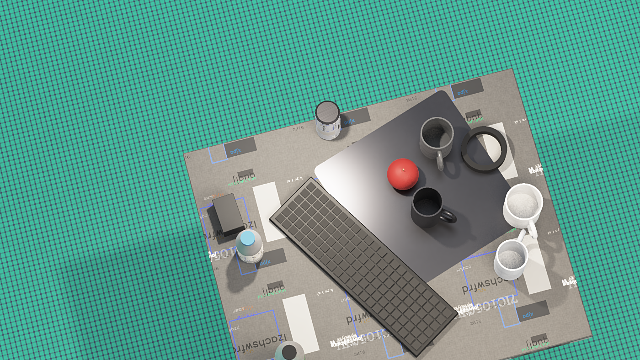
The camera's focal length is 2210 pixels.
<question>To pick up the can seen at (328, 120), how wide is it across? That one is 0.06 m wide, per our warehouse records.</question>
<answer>0.06 m.</answer>
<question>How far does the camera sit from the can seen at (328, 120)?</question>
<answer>Approx. 5.48 m.</answer>
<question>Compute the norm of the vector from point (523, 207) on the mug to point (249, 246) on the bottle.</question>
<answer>Approx. 0.71 m.</answer>
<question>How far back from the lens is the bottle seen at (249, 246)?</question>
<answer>Approx. 5.43 m.</answer>
